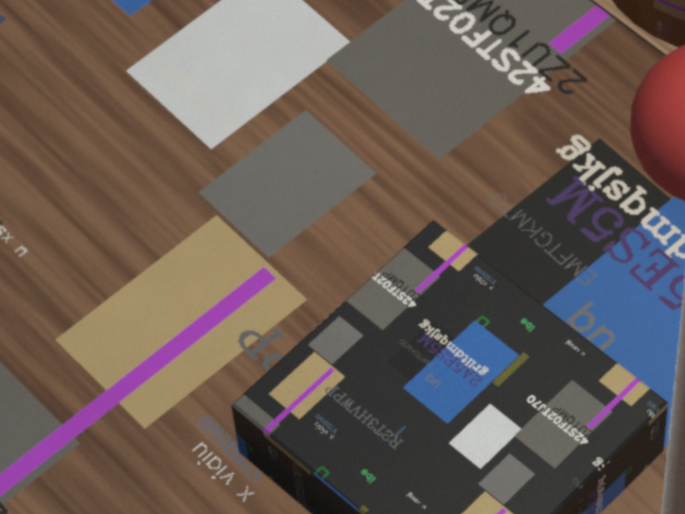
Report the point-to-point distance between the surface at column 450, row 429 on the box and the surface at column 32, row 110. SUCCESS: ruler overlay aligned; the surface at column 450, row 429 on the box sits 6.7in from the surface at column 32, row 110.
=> 6.7in.
